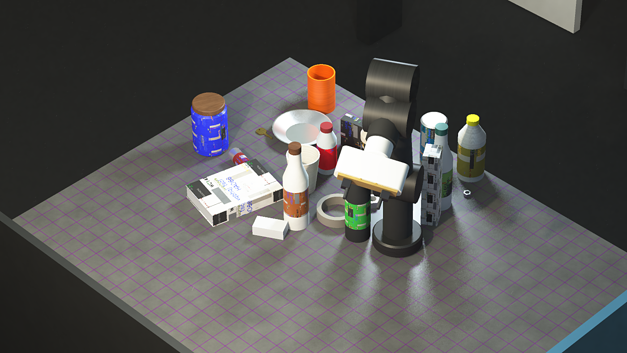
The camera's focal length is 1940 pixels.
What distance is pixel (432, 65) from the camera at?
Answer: Pixel (432, 65) has a depth from the camera of 6.21 meters.
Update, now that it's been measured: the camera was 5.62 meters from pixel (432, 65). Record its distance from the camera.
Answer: Pixel (432, 65) has a depth from the camera of 5.62 meters.
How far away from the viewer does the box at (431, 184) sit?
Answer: The camera sees the box at (431, 184) at a depth of 4.08 meters.
